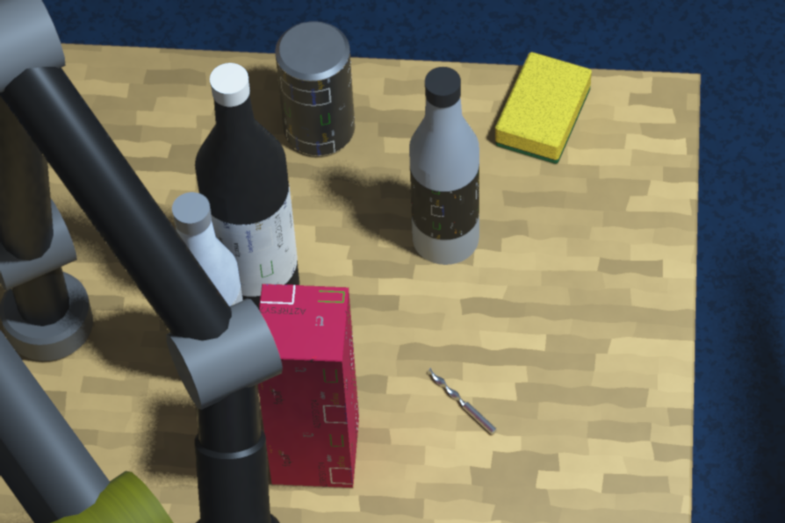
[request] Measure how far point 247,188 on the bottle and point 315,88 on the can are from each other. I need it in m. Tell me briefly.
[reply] The distance is about 0.2 metres.
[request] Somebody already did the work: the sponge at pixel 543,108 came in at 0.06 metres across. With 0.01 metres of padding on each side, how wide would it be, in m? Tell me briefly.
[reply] Going by the figure you gave, it's 0.08 metres.
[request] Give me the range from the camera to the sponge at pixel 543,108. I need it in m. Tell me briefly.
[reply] It's 2.14 metres away.
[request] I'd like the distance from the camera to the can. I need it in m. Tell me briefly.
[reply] Depth: 2.07 metres.
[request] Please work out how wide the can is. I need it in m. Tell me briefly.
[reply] 0.06 metres
